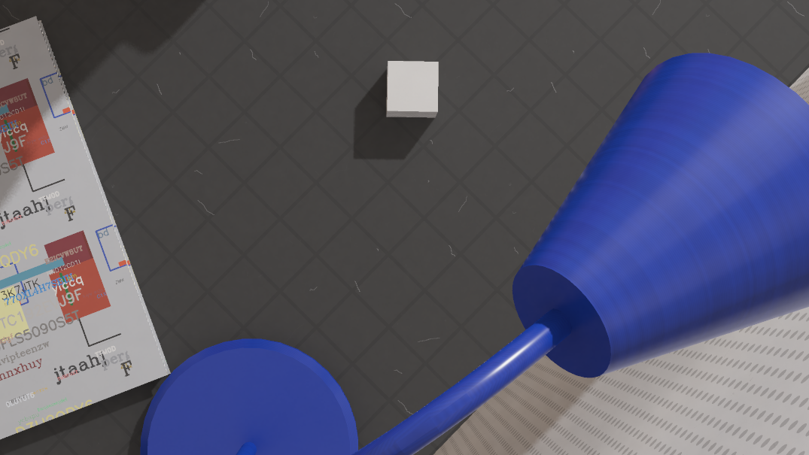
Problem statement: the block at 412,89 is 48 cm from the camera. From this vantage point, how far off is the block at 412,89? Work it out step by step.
Depth ~ 48.0 cm (as stated)
So the depth is 48.0 cm.
